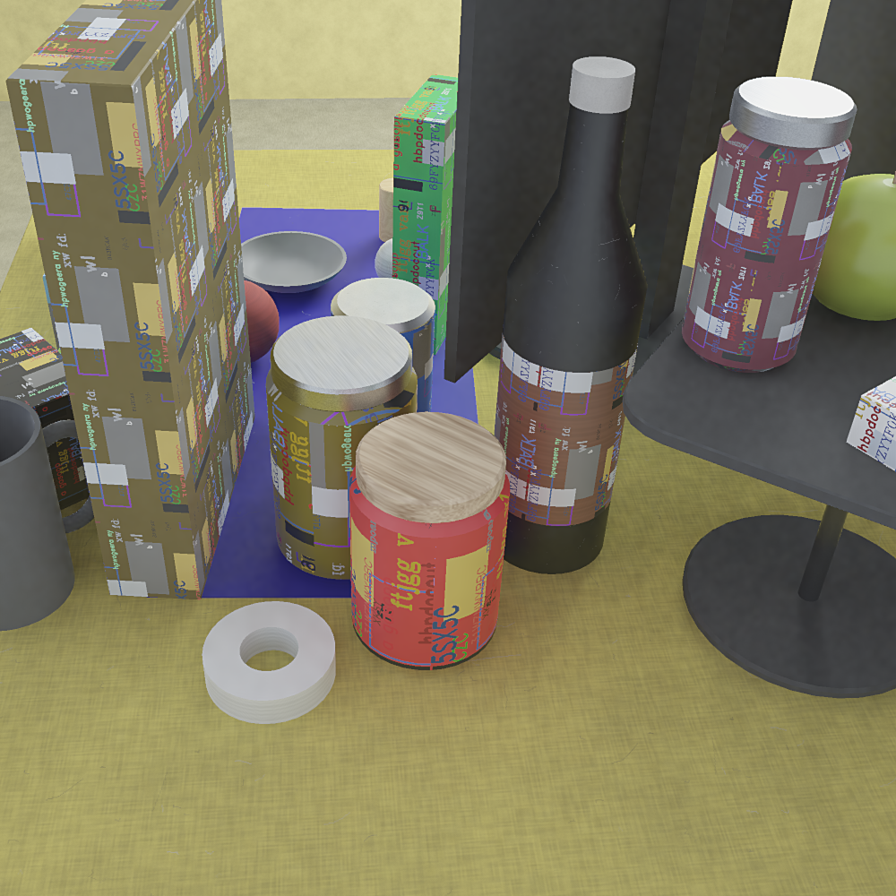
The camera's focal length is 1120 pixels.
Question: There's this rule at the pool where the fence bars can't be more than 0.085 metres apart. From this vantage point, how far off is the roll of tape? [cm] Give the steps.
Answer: Real size ~ 7.1 cm
Edges: (202, 662), (335, 662)
Size in the image = 335 - 202 = 133 px
Depth = focal length * real size / size in the image = 1120 * 7.1 / 133 = 59.8 cm
